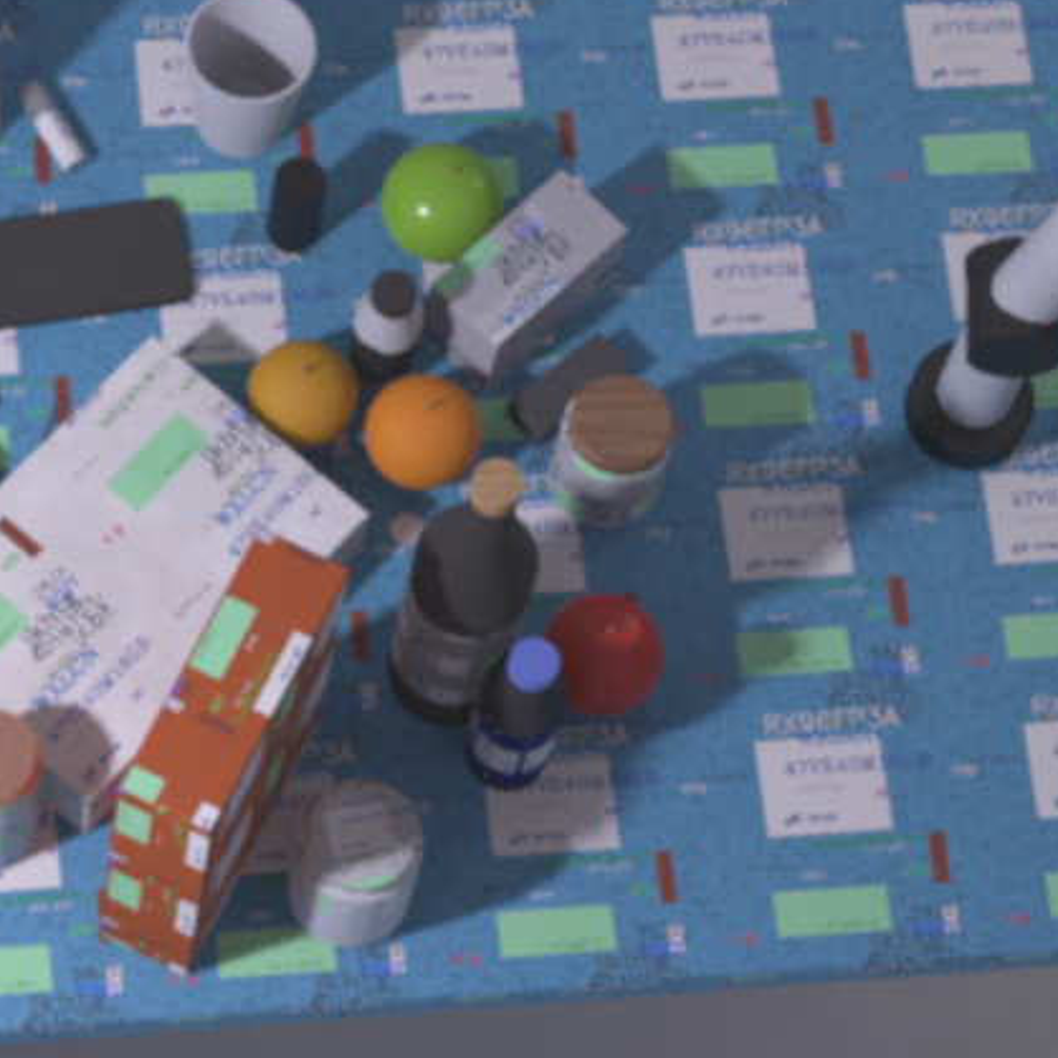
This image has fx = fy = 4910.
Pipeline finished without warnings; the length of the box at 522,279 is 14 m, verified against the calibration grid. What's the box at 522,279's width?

8 centimeters.

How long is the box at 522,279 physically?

About 14 centimeters, going by the photo. Is 14 m a typo?

